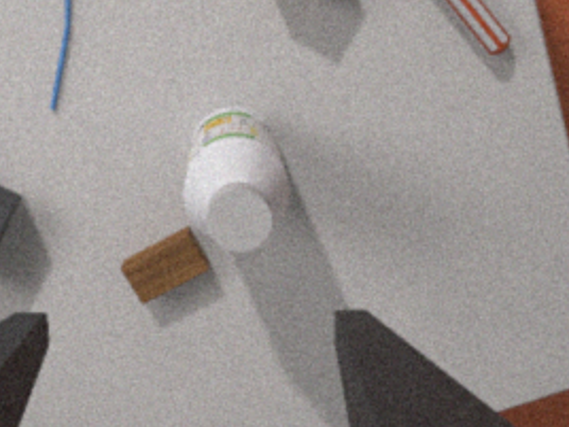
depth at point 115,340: 21 inches
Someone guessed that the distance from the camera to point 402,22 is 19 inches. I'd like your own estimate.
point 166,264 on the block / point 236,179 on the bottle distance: 6 inches
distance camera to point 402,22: 20 inches
